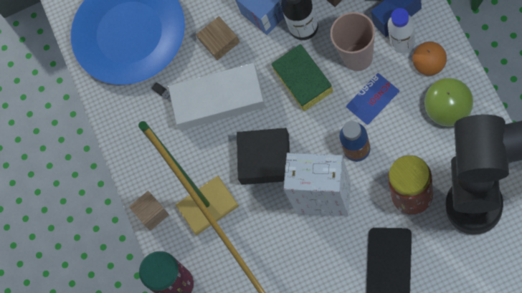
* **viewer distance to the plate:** 2.09 metres
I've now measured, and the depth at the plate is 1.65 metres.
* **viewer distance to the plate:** 1.65 metres
